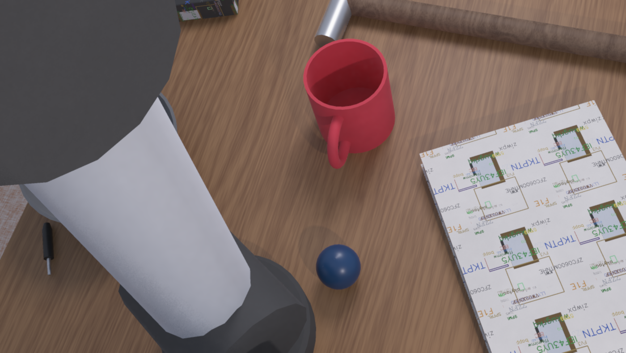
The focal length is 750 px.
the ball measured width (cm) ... 3.9
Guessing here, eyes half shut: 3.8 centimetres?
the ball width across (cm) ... 3.9
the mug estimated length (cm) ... 10.9
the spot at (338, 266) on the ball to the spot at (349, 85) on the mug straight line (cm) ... 20.6
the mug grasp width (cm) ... 7.4
